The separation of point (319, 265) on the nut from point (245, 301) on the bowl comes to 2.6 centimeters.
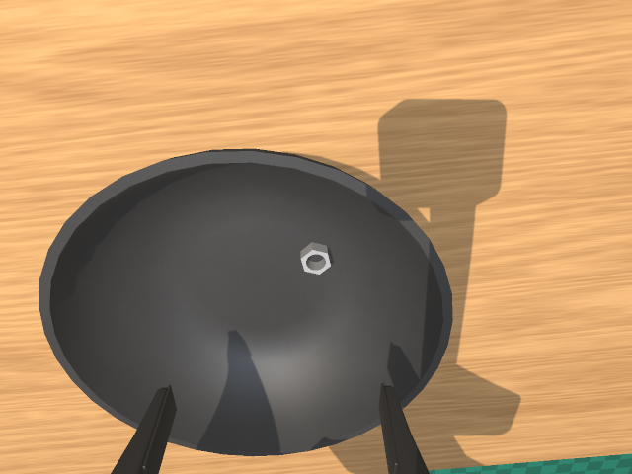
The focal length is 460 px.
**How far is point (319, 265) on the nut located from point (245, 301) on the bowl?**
2.6 centimeters.

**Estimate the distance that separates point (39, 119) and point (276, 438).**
10.7 centimeters.

